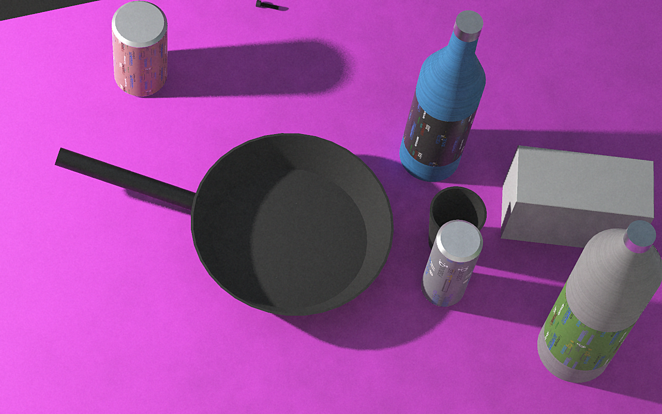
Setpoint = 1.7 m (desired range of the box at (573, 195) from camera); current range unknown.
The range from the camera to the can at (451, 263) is 1.85 m.
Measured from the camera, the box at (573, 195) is 1.93 m away.
